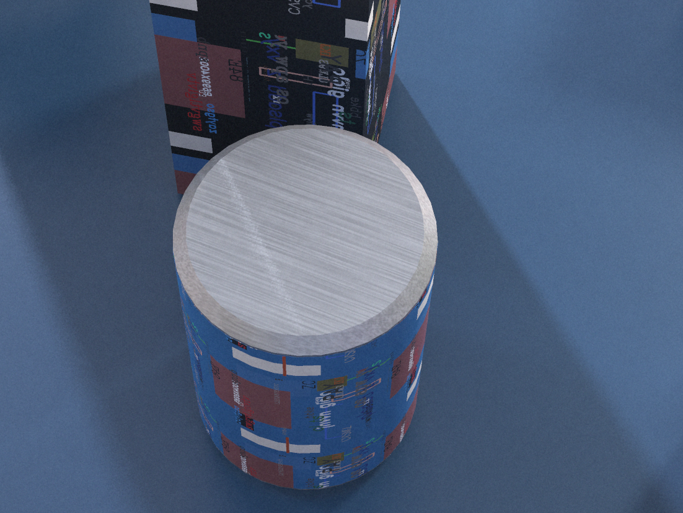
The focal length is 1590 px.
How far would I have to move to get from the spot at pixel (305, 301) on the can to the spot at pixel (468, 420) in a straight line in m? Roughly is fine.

0.12 metres

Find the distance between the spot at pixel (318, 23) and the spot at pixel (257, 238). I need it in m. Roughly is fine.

0.07 metres

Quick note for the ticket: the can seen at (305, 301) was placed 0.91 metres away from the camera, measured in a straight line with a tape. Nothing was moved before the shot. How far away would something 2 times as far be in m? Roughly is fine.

1.82 metres

